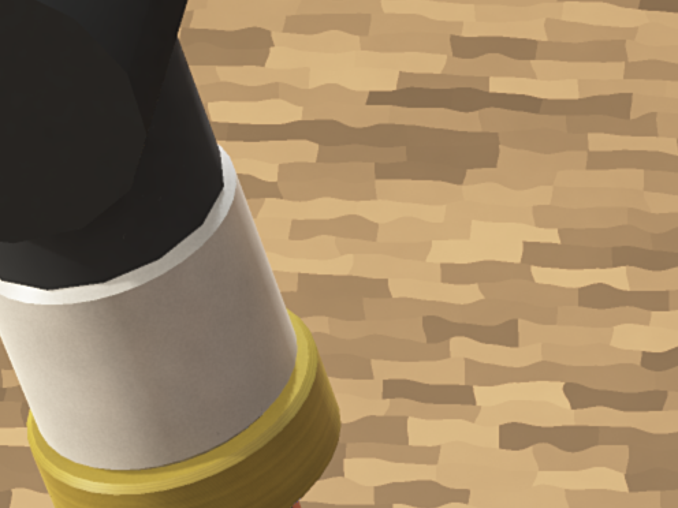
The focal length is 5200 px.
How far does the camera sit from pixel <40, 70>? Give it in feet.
around 4 ft

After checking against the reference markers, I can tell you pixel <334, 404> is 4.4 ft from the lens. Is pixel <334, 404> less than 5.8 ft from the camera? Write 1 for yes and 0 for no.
1

